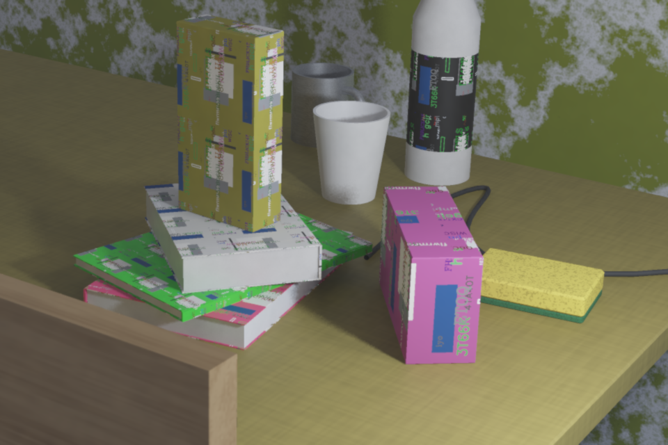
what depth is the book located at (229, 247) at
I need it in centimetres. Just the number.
116.2

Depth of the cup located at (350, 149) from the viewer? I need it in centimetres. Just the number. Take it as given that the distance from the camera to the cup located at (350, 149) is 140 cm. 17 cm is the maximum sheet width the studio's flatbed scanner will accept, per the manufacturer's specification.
140

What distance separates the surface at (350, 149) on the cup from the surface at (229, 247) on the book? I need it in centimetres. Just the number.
29.8

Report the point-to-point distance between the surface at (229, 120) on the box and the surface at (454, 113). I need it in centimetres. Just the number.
38.9

